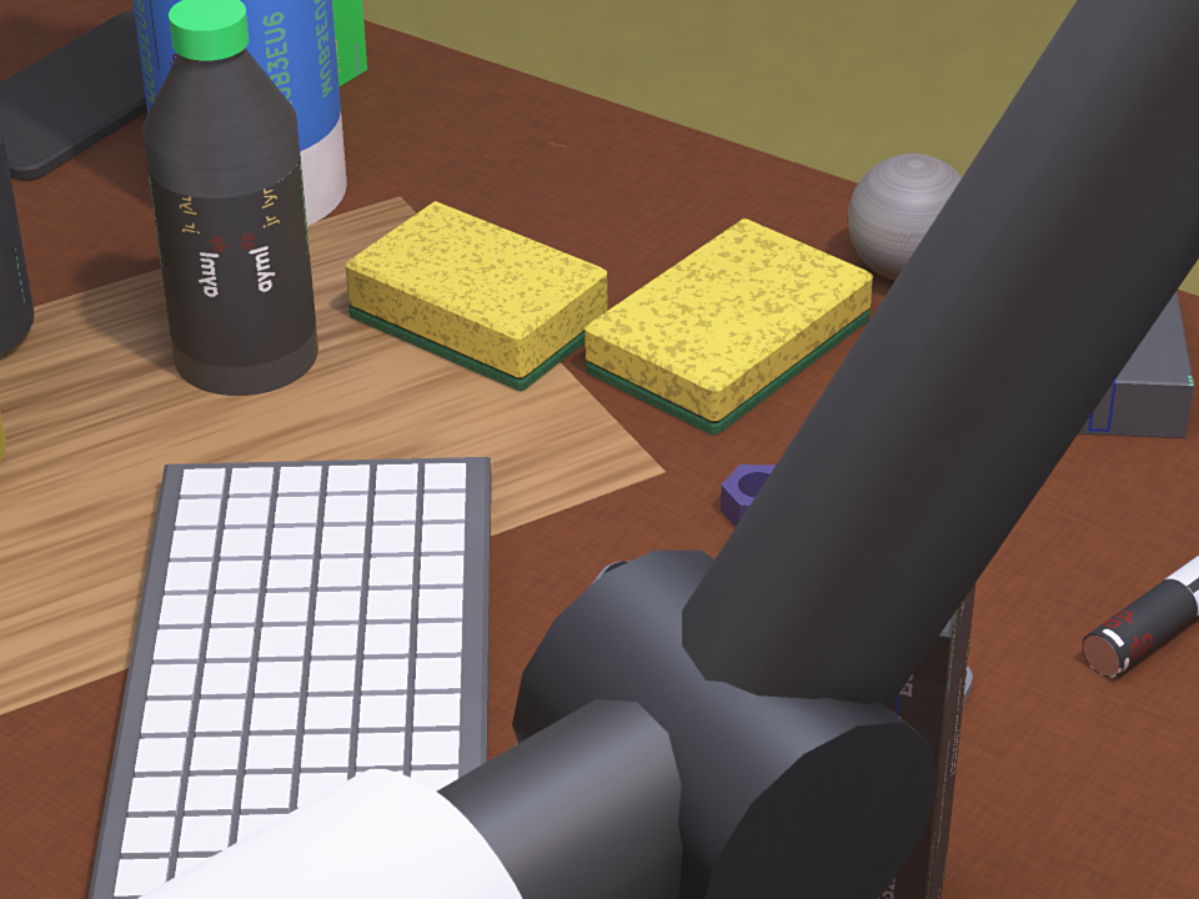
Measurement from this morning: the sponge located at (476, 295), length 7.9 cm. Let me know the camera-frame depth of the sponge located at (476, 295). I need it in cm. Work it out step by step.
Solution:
Physical size ≈ 7.9 cm, as given
Opposite edges: (363, 250), (585, 339)
Apparent size = √((585 − 363)² + (339 − 250)²) = 239 px
Focal length ≈ 2580 px
Depth = focal length × physical size ÷ apparent size = 2580 × 7.9 ÷ 239 = 85.3 cm
